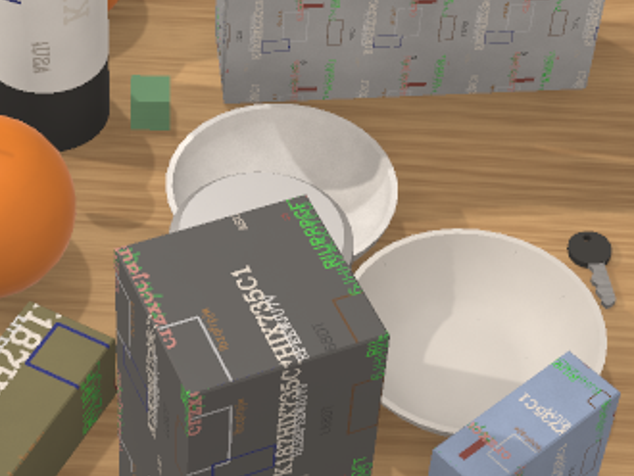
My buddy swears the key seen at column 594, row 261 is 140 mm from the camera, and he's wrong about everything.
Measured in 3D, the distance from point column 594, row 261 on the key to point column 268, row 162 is 162 mm.
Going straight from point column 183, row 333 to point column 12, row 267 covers 235 mm.
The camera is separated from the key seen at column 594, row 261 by 973 mm.
